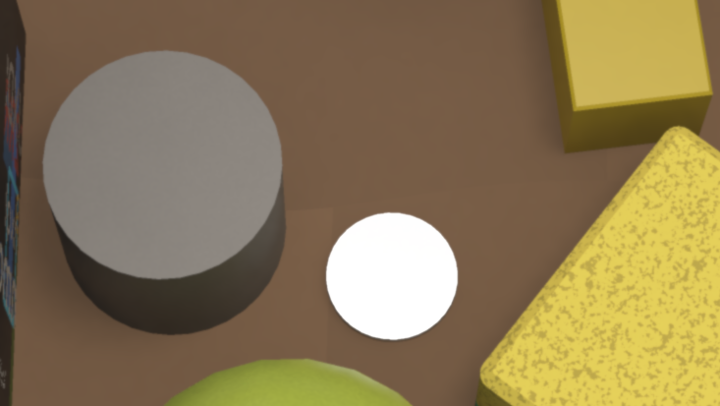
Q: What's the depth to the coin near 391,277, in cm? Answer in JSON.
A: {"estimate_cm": 56}
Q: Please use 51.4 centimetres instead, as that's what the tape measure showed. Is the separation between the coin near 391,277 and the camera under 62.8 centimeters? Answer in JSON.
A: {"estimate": true}
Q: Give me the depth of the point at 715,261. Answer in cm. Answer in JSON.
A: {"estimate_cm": 49.1}
